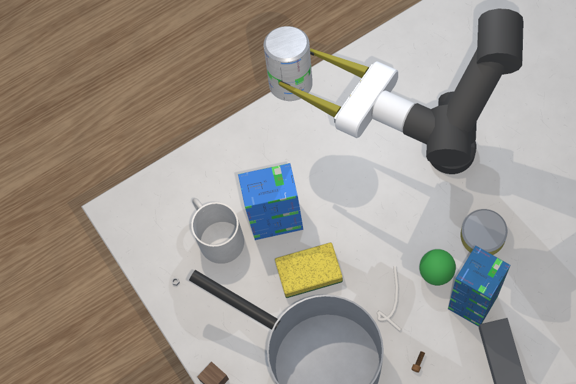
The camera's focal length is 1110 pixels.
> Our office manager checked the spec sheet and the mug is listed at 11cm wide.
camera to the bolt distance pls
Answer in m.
approximately 2.54 m
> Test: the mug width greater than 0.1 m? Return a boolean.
true
